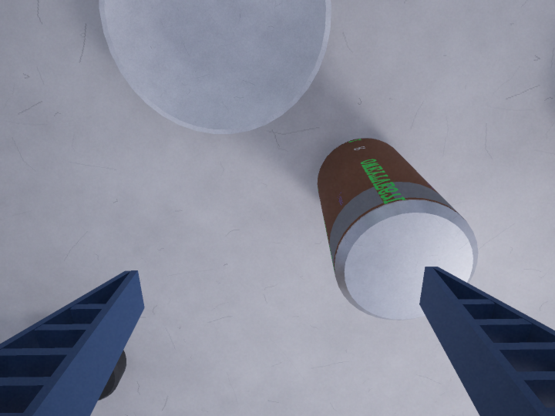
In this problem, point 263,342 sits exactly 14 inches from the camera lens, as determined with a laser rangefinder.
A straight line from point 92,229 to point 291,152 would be 7.1 inches long.
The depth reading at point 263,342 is 14 inches.
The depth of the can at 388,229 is 6.5 inches.
